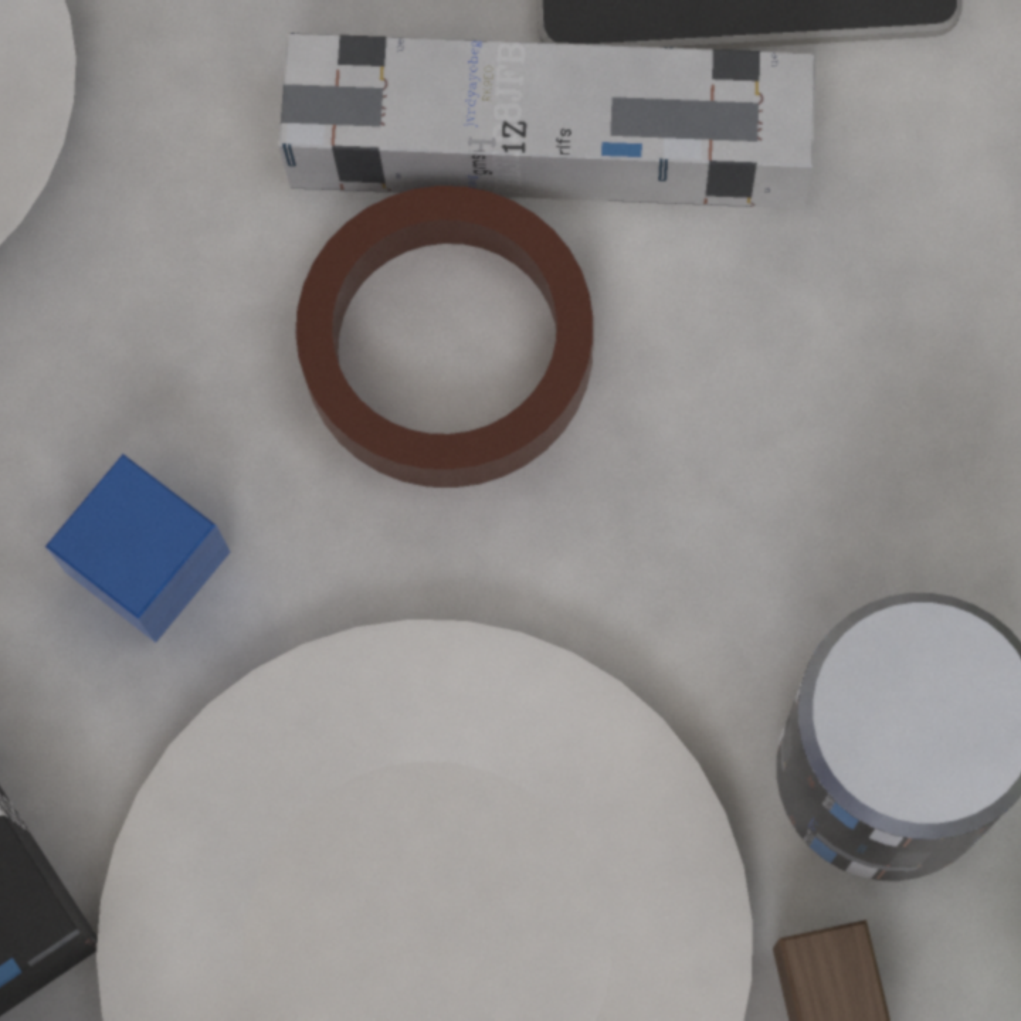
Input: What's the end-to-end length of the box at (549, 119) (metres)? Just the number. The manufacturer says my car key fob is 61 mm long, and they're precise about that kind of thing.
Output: 0.18
